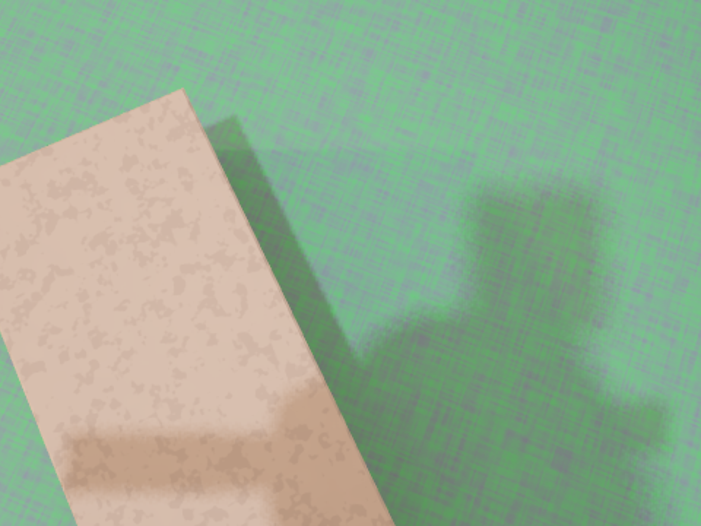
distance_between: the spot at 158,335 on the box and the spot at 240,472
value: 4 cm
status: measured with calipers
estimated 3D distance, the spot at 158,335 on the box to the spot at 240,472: 4 cm.
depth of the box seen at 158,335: 19 cm.
